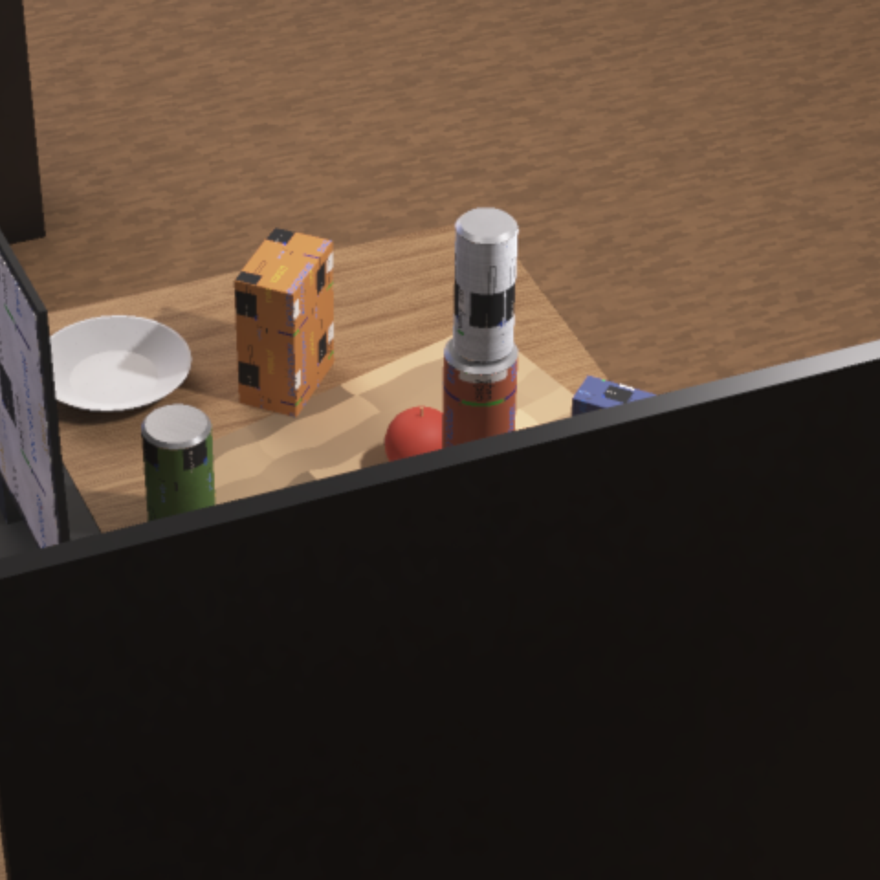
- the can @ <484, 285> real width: 0.05 m
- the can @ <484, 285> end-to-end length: 0.14 m
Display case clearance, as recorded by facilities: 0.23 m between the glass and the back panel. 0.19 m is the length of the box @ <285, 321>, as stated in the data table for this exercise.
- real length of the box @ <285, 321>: 0.19 m
